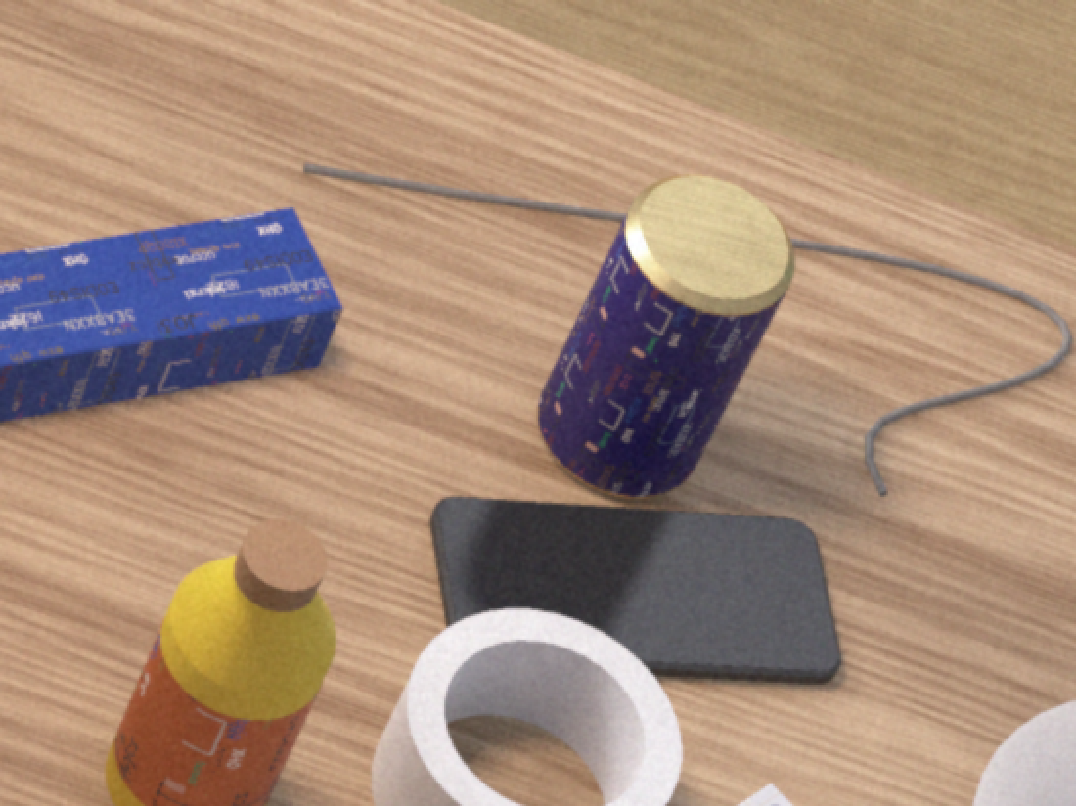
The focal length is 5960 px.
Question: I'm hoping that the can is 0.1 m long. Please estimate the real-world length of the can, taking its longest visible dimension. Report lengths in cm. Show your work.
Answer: Distance from the camera ≈ 224.2 cm
Edges: (589, 486), (738, 188)
Size in pixels = √((738 - 589)² + (486 - 188)²) = 333 px
Real size = distance from the camera · size in pixels / focal length = 224.2 · 333 / 5960 = 12.5 cm
